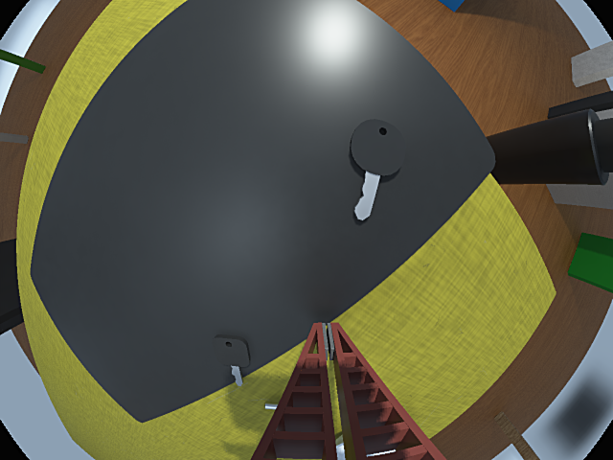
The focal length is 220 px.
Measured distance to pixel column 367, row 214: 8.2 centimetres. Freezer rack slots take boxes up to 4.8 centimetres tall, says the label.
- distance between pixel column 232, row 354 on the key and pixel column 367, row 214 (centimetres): 8.7
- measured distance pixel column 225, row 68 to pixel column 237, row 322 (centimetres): 11.3
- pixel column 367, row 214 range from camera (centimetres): 8.2
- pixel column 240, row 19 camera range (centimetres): 7.1
